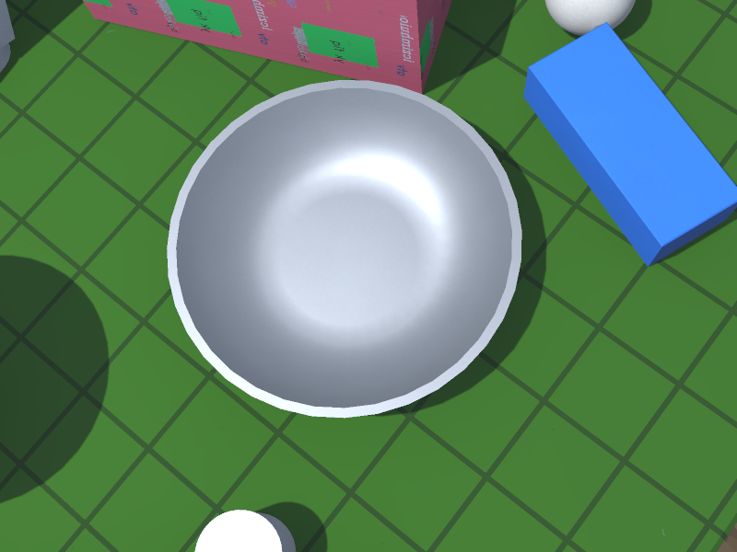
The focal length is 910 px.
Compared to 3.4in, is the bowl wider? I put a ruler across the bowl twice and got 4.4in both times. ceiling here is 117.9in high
yes
